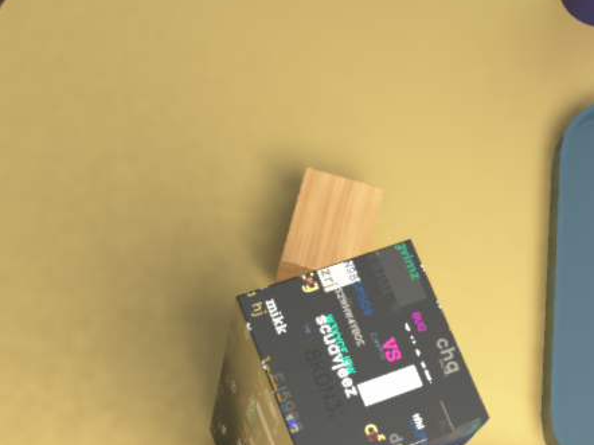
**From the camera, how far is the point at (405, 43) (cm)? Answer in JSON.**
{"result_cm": 75.3}

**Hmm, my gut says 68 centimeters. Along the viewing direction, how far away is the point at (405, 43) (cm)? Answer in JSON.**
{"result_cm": 75.3}

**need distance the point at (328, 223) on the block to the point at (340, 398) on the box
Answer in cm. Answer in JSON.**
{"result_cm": 21.1}

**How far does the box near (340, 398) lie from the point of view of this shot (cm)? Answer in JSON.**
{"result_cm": 46.5}

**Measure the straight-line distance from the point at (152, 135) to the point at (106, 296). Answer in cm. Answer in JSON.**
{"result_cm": 9.4}

